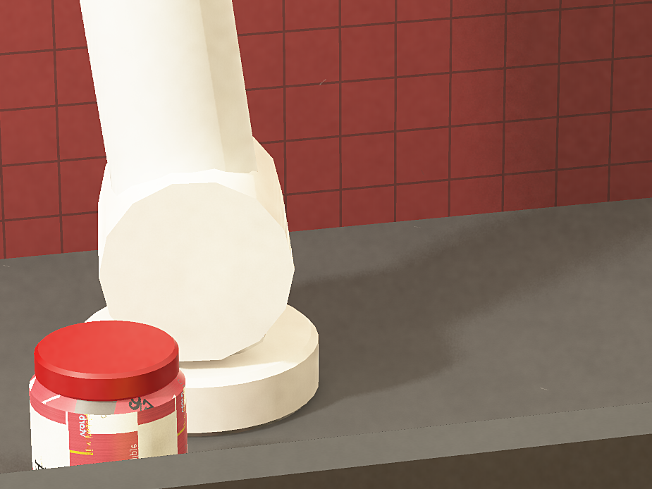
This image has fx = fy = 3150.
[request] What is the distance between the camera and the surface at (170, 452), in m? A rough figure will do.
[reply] The z-distance from the camera to the surface at (170, 452) is 1.59m.
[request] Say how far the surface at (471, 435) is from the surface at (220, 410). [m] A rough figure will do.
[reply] A straight line from the surface at (471, 435) to the surface at (220, 410) would be 0.87m long.
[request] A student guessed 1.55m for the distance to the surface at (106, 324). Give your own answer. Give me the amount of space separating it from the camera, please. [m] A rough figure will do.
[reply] In camera coordinates, the surface at (106, 324) has a depth of 1.62m.
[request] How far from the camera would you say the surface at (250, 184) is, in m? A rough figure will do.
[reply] The distance between the lens and the surface at (250, 184) is 1.72m.
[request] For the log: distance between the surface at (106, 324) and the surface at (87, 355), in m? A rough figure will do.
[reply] From the surface at (106, 324) to the surface at (87, 355) it is 0.04m.
